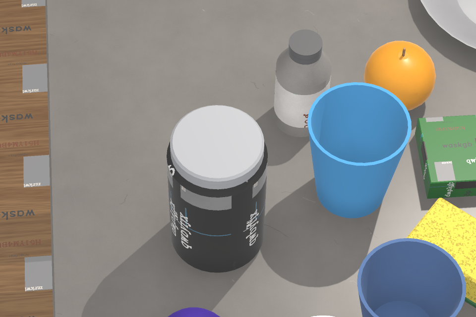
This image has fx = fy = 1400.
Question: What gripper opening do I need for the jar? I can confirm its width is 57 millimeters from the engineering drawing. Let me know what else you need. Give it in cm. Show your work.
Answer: Actual size = 5.7 cm (given)
No estimate is needed, so the answer is 5.7 cm.
